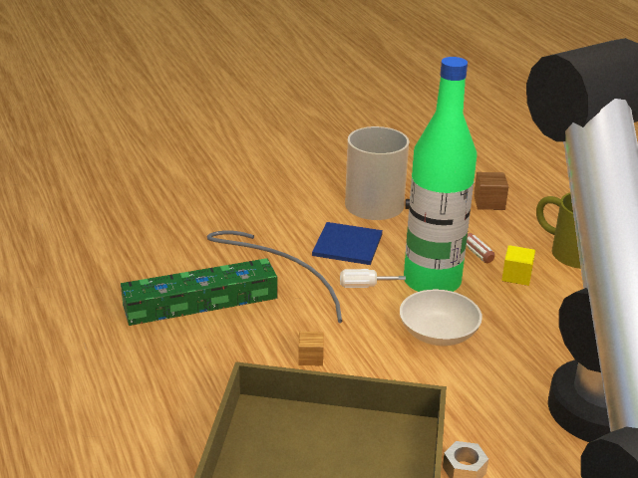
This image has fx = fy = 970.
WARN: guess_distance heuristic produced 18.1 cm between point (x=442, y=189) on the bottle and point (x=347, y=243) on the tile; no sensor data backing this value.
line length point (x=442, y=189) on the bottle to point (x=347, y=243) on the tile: 21 cm.
